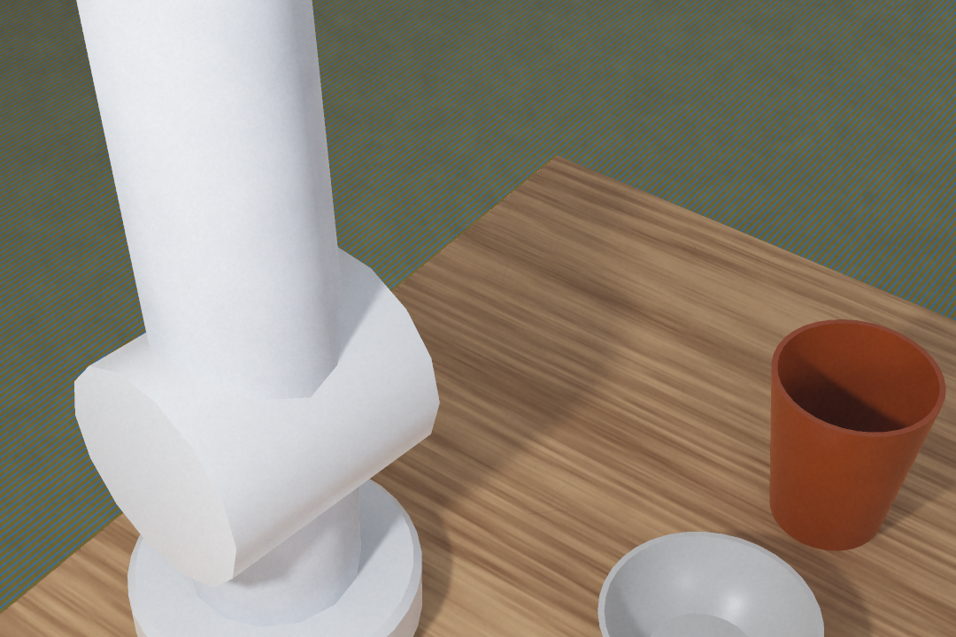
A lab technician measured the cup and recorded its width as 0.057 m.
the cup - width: 0.057 m
